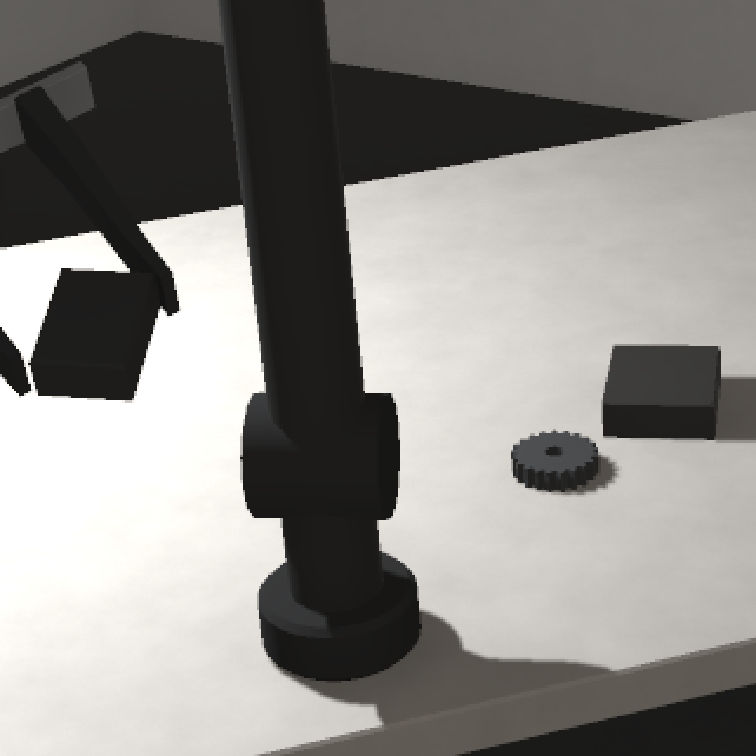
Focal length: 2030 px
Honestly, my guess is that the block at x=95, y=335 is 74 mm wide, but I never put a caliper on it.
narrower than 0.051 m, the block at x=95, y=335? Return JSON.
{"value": true}

